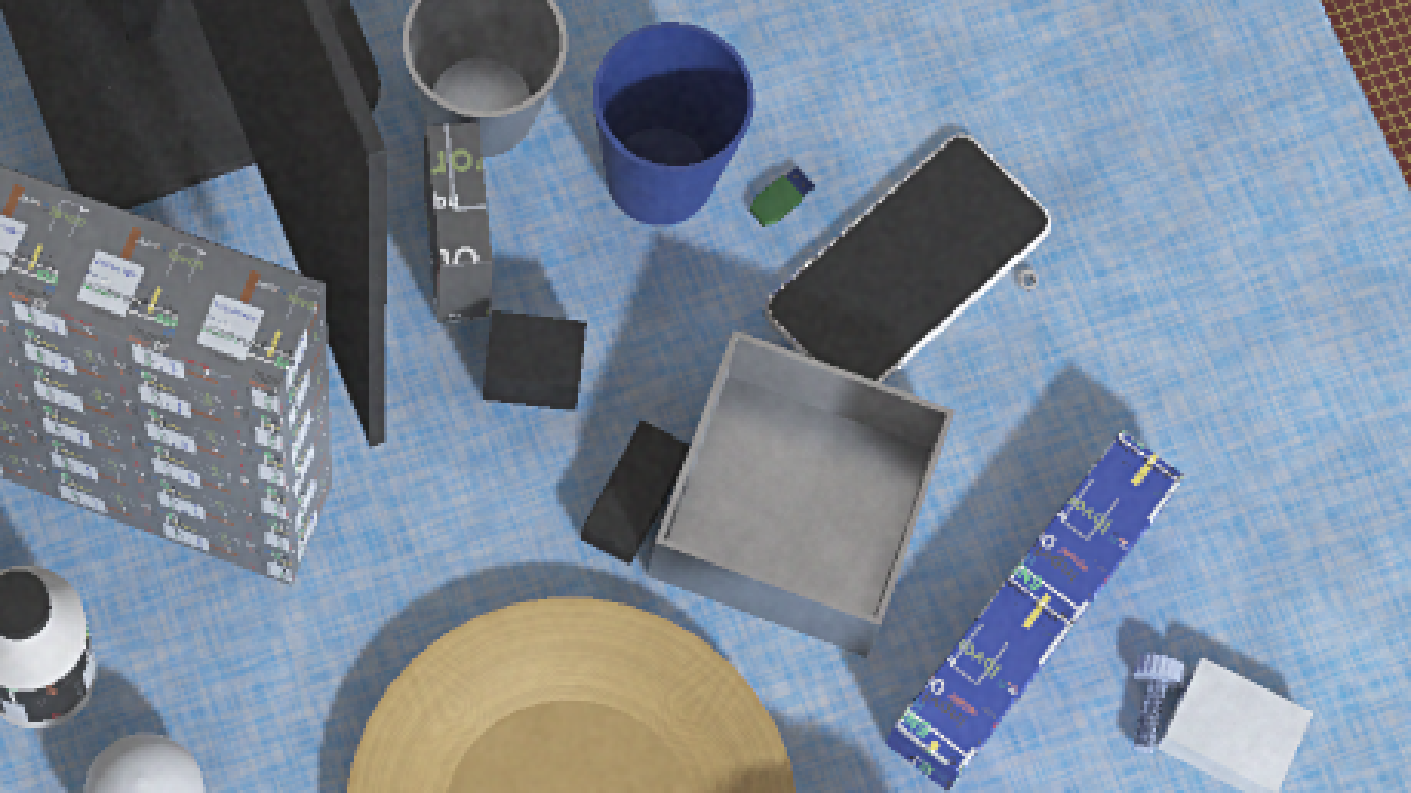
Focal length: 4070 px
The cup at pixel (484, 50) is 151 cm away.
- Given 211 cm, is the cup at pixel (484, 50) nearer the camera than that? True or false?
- True
